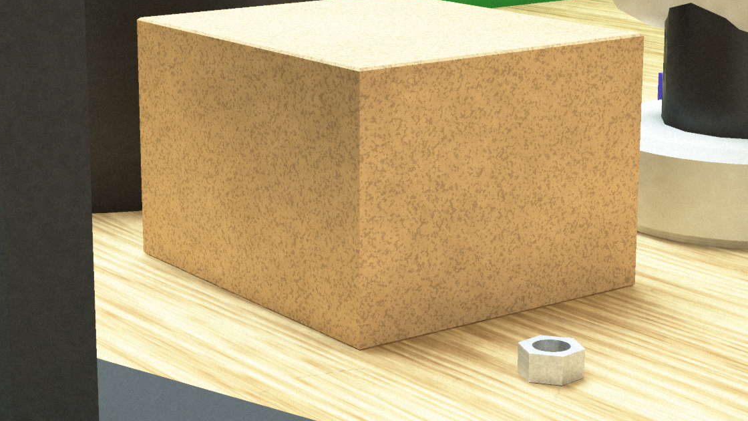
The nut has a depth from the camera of 46.2 cm.
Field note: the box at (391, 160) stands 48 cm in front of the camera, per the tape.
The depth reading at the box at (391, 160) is 48 cm.
